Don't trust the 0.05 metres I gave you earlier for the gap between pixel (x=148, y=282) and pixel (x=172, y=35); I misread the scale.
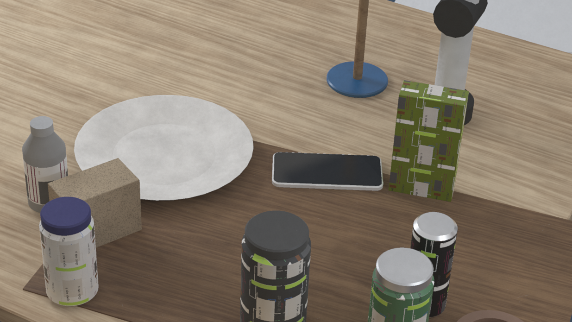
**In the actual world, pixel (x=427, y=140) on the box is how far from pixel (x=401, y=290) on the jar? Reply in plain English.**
The Euclidean distance from pixel (x=427, y=140) on the box to pixel (x=401, y=290) on the jar measures 0.33 metres.

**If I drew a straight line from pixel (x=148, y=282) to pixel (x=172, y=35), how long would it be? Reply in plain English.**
Measured in 3D, the distance from pixel (x=148, y=282) to pixel (x=172, y=35) is 0.61 metres.

